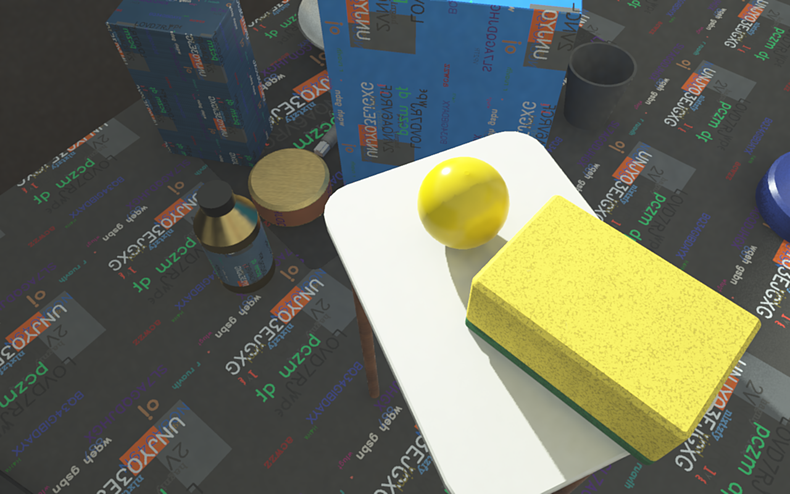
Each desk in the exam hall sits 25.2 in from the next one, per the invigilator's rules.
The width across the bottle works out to 2.2 in.
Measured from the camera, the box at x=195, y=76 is 22.5 in away.
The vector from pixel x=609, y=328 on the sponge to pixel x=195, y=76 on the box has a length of 19 in.
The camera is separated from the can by 24.1 in.
